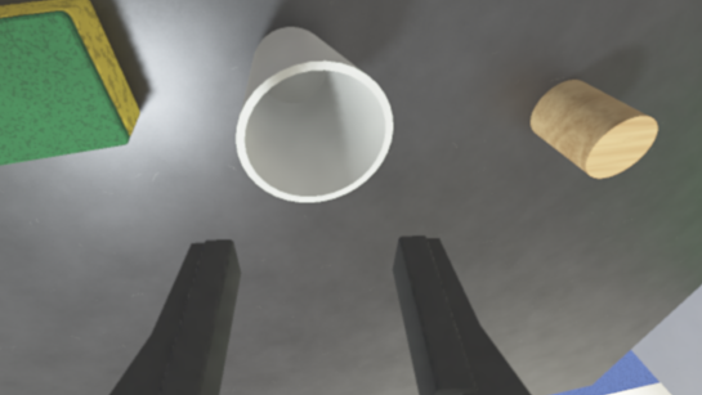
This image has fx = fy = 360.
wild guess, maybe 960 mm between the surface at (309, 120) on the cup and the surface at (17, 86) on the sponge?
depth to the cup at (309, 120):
209 mm
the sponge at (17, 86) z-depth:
151 mm
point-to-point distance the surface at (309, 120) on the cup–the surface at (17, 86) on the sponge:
136 mm
